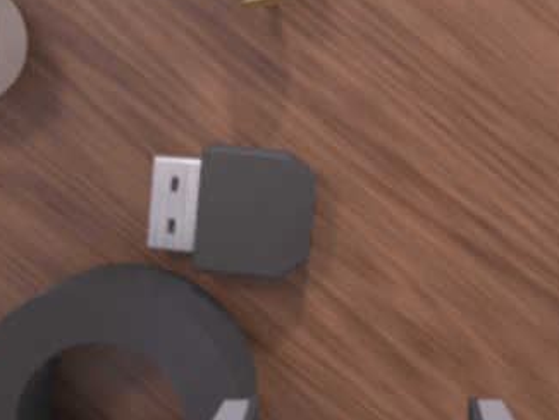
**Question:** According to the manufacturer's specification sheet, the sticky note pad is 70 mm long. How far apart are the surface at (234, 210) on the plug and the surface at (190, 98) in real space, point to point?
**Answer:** approx. 26 mm

